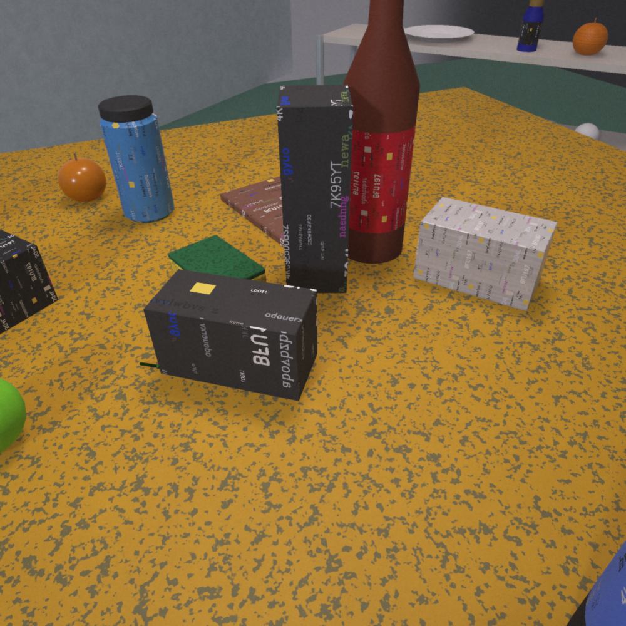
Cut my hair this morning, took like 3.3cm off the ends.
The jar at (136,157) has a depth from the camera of 61.7cm.
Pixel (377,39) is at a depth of 46.7cm.
